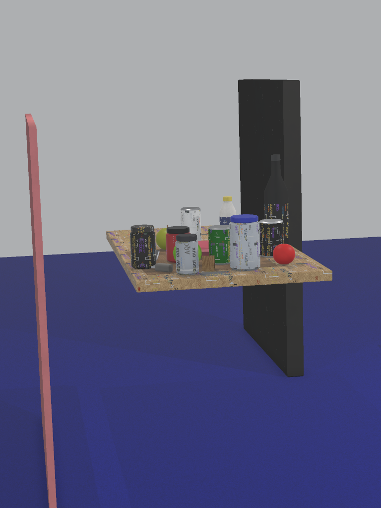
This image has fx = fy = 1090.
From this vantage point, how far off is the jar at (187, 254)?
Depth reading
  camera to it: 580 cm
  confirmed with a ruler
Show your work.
Distance from the camera: about 580.0 cm (from the question)
Answer: 580.0 cm
